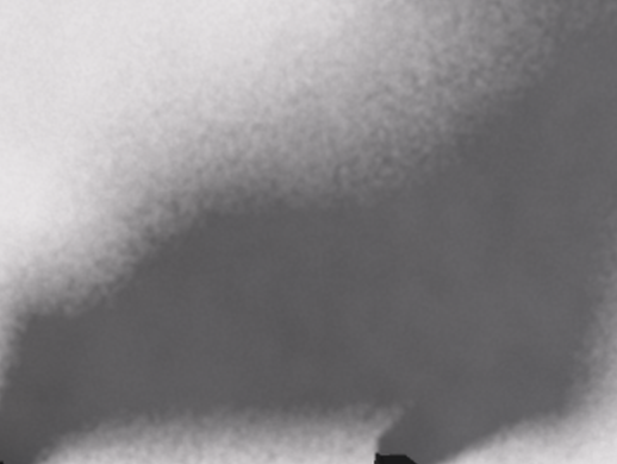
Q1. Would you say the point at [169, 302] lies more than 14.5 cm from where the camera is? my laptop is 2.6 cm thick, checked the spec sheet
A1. No

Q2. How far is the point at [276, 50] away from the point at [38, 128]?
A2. 4.3 cm

